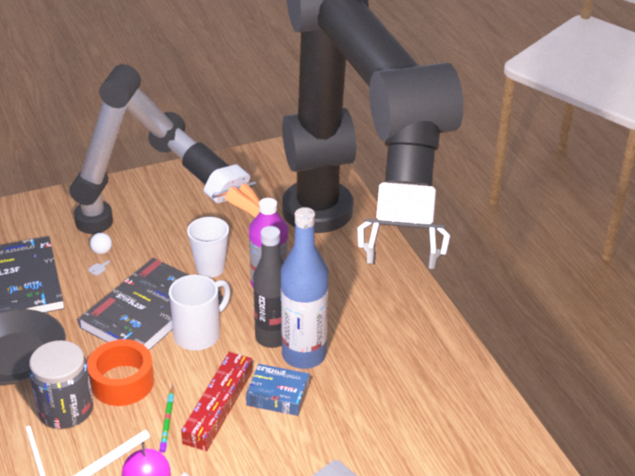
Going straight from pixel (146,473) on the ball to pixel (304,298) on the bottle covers 0.4m.
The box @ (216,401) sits 1.8m from the camera.
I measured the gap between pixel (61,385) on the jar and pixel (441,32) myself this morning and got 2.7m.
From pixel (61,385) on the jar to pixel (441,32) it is 2.7m.
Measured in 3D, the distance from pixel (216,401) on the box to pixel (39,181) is 1.8m.
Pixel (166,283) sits 2m from the camera.
